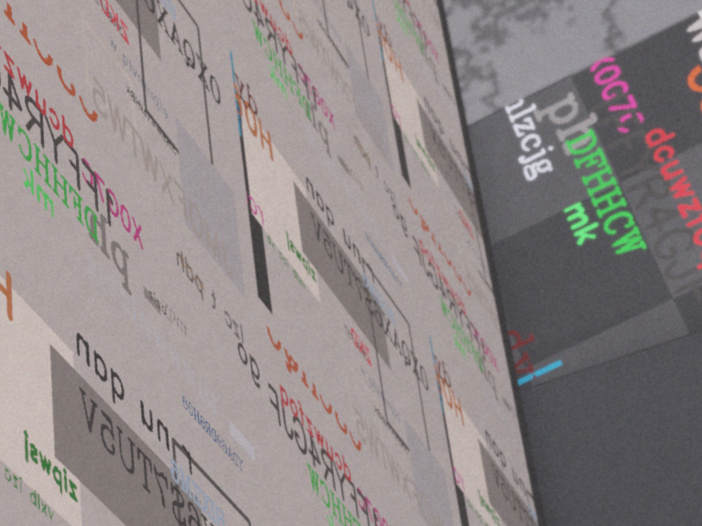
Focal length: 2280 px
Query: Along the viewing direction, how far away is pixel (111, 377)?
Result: 320 millimeters
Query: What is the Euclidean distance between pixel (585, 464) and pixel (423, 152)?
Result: 125 millimeters
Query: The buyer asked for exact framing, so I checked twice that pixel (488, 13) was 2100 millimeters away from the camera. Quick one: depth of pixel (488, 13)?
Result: 2100 millimeters
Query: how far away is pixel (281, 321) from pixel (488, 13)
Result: 1705 millimeters
